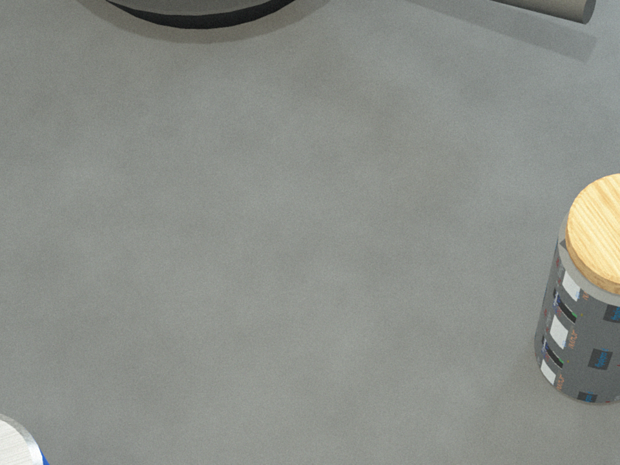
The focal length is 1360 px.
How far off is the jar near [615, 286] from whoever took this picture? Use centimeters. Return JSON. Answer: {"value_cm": 65.8}
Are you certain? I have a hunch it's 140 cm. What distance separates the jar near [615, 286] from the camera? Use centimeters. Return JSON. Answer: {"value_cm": 65.8}
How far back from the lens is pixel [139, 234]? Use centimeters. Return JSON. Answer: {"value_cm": 84.9}
